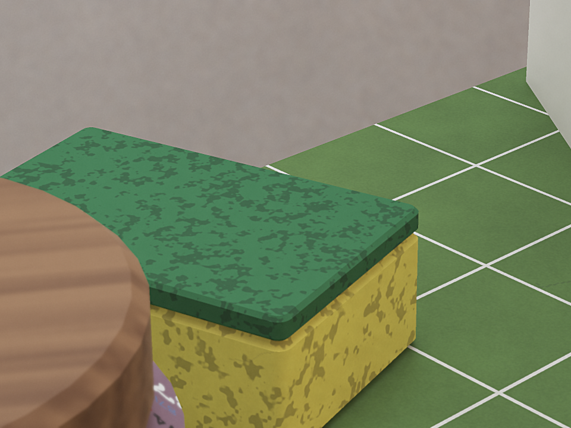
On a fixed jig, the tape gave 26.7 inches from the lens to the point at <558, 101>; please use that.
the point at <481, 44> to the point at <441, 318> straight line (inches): 26.5
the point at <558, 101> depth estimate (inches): 26.7
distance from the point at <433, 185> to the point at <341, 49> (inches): 19.1
